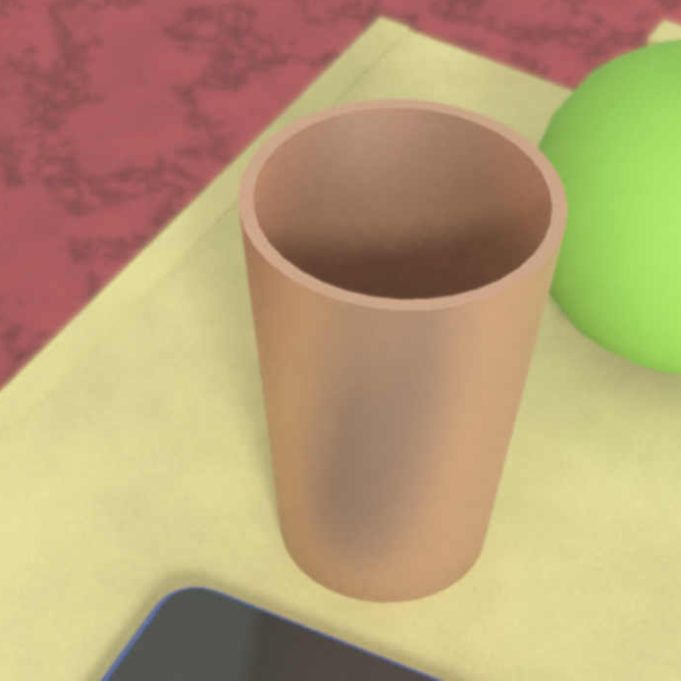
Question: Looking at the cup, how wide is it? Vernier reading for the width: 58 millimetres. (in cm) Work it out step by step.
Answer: Physical size = 5.8 cm (from the question)
There's nothing to calculate: the width is 5.8 cm.
